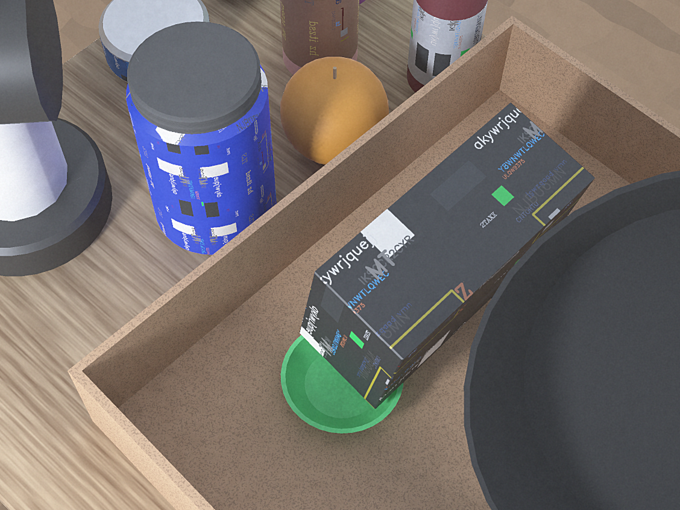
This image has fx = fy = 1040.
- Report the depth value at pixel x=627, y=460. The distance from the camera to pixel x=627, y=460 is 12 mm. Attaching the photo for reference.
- I think there's been a mix-up: it looks like 543 mm, not 12 mm.
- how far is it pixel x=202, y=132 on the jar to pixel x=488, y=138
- 170 mm
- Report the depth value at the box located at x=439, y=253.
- 592 mm
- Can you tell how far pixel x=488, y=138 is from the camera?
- 626 mm
